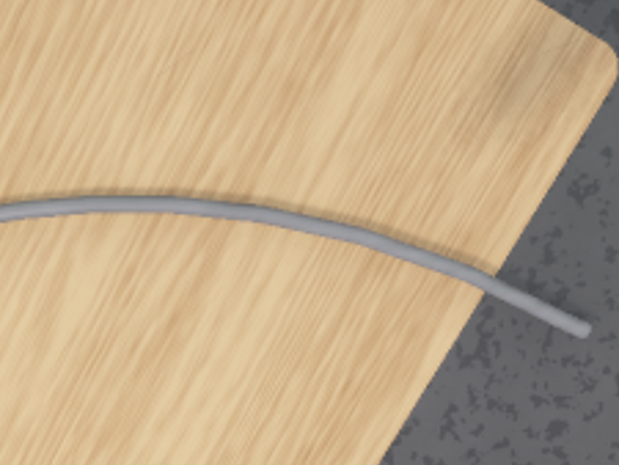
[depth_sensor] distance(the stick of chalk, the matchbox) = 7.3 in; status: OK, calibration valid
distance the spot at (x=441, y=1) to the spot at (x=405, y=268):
3.3 in.
